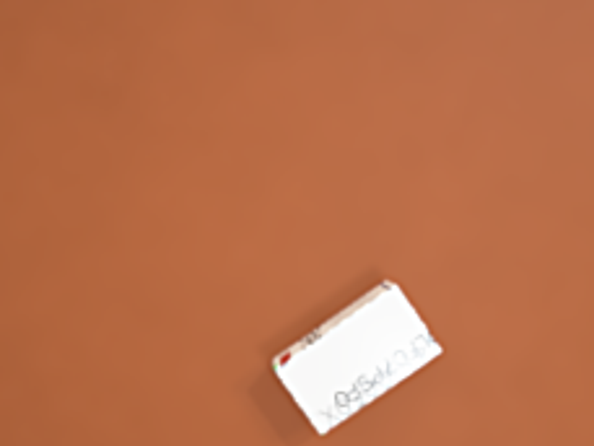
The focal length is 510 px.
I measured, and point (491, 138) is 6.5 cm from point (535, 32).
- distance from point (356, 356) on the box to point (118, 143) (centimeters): 18
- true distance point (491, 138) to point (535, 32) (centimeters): 6.5
